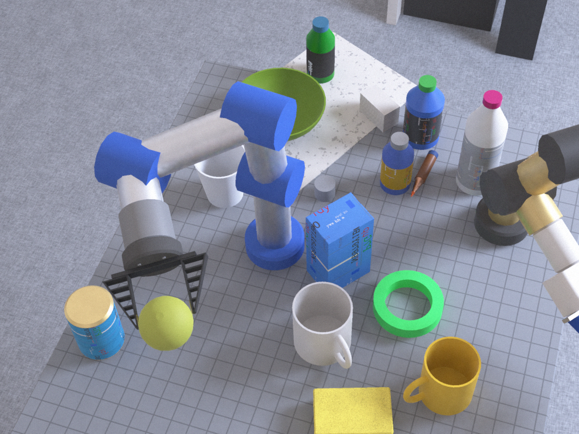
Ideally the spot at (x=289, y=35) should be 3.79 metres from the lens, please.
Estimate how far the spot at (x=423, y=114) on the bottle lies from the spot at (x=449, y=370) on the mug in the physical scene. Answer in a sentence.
As the crow flies, the spot at (x=449, y=370) on the mug to the spot at (x=423, y=114) on the bottle is 0.46 metres.
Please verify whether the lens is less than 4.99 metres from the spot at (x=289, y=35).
yes
